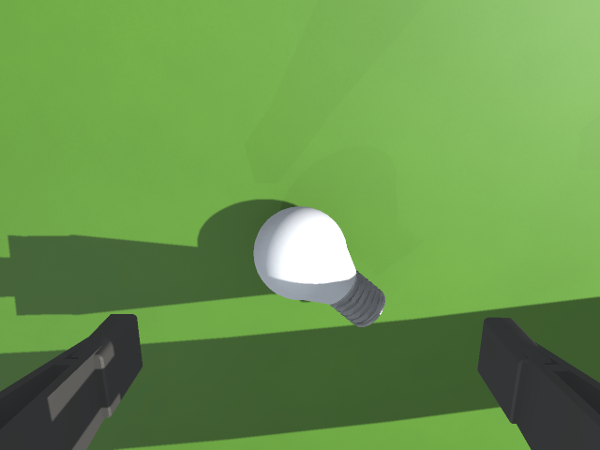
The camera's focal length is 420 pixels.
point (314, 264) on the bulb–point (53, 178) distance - 10 cm
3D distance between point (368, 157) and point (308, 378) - 11 cm
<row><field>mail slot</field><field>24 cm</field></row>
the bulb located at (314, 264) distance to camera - 13 cm
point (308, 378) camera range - 20 cm
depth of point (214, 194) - 15 cm
